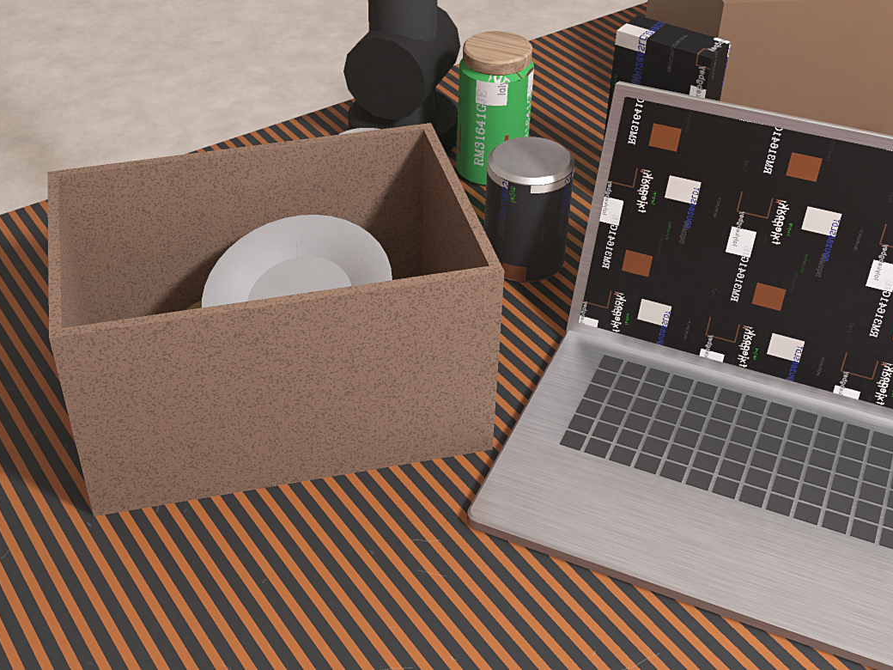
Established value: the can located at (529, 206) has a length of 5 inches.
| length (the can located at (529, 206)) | 5 inches. |
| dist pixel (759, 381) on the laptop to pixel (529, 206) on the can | 9.2 inches. |
